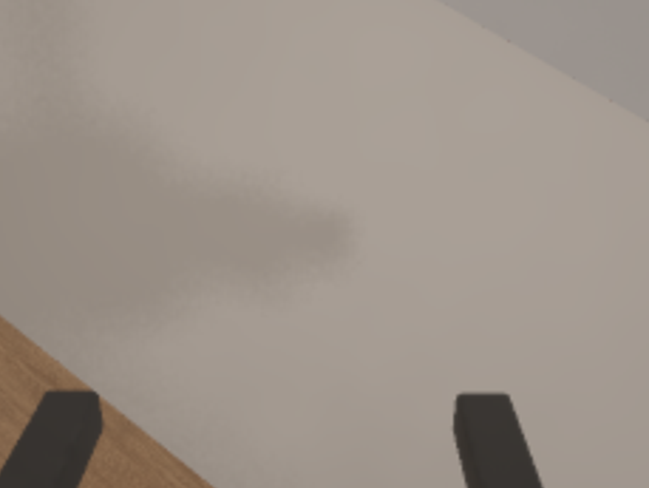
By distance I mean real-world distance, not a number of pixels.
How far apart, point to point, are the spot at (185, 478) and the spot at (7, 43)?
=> about 45.7 inches
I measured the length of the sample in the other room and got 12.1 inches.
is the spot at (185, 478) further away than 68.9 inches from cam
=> no
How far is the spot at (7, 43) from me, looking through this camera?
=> about 11.6 inches
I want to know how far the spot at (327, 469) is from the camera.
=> about 10.7 inches
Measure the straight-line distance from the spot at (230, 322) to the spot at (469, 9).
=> about 5.9 inches
